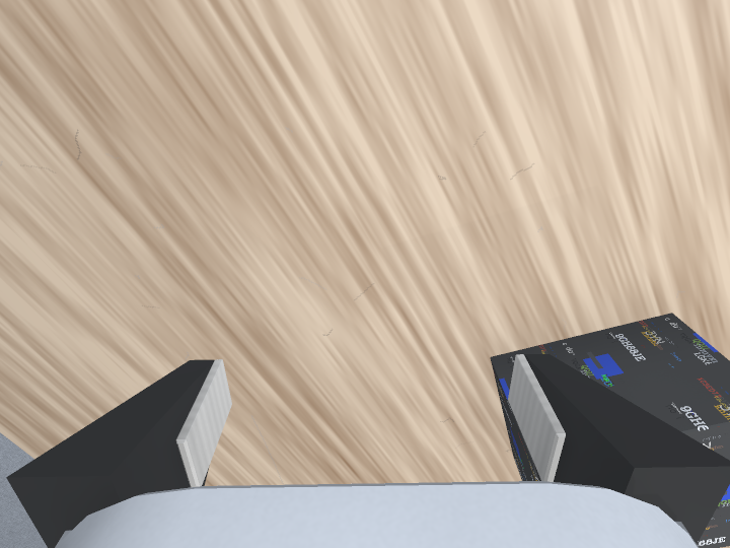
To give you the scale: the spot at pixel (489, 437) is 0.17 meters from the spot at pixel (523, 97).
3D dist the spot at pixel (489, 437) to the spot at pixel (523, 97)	0.17 meters.
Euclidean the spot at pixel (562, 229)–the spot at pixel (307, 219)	0.105 meters.
